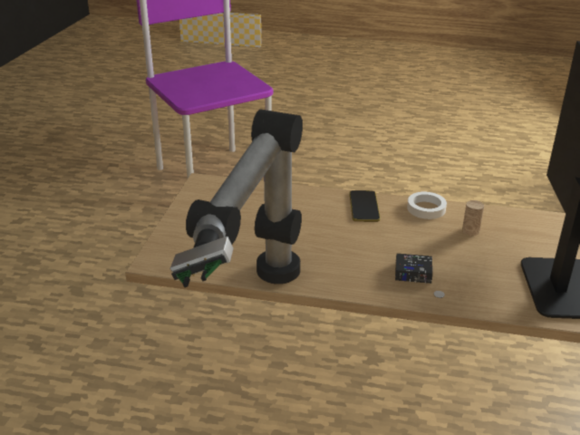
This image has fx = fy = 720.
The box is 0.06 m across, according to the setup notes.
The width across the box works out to 0.06 m.
